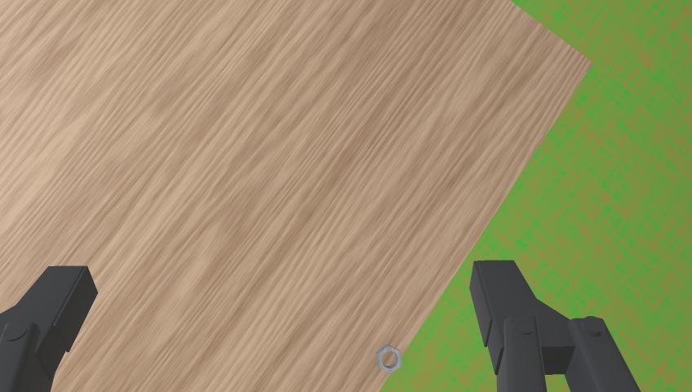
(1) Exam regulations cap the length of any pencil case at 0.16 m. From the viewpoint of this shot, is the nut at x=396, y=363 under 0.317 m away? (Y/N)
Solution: Y
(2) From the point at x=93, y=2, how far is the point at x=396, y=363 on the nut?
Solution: 0.195 m
